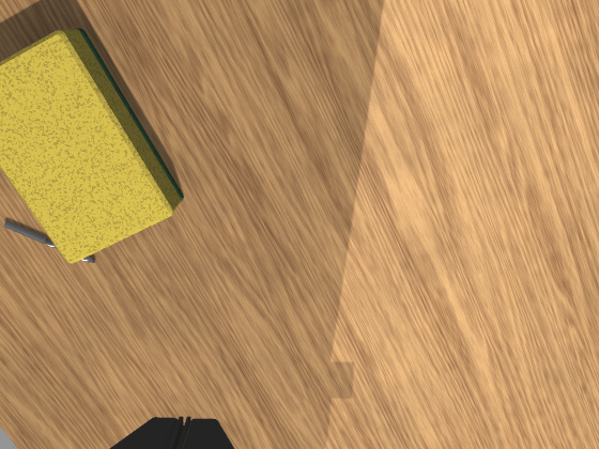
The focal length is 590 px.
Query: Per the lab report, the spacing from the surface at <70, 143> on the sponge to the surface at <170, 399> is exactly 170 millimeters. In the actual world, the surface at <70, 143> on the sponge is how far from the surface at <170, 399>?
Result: Using the given value, 170 millimeters.
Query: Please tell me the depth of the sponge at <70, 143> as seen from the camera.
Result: 283 millimeters.
